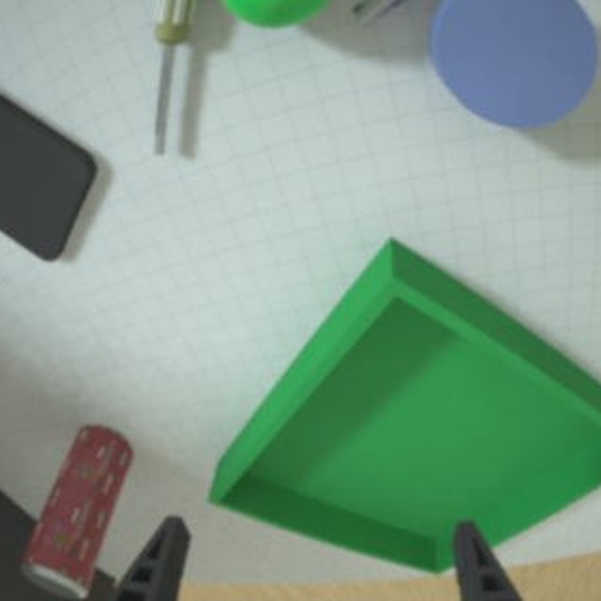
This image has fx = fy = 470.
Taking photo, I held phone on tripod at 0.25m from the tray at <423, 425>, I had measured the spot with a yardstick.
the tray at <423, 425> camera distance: 0.25m.
